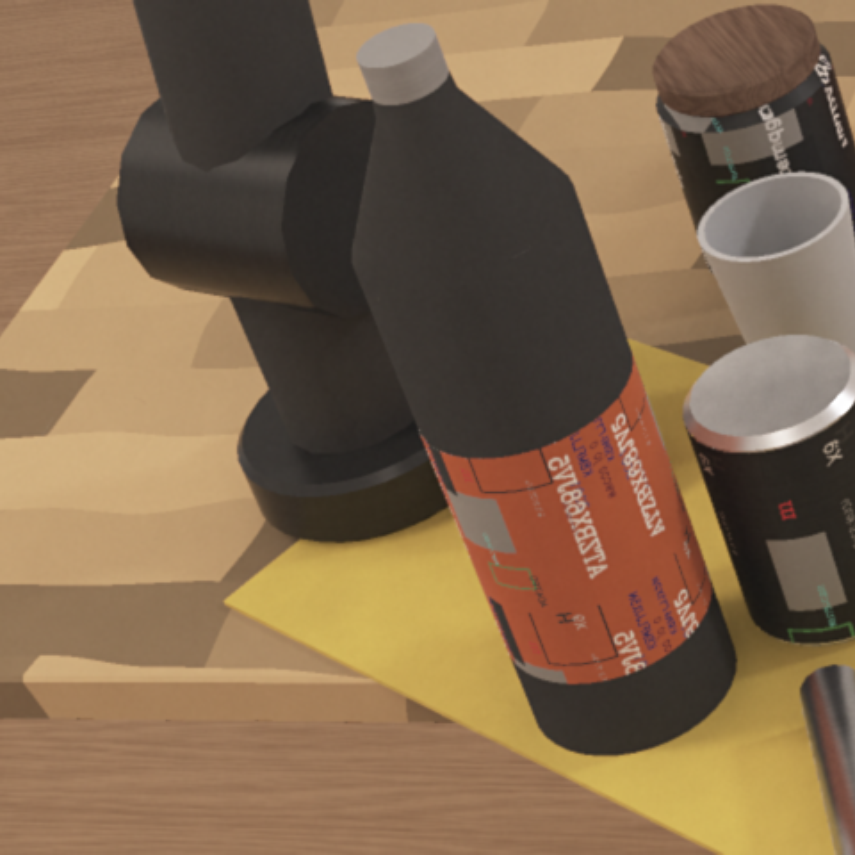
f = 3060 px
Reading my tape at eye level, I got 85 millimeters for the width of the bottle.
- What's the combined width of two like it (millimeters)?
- 170 millimeters
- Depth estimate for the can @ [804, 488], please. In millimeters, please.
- 1192 millimeters
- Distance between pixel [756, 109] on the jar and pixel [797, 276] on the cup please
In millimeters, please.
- 129 millimeters
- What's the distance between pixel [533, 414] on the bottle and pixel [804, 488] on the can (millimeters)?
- 125 millimeters
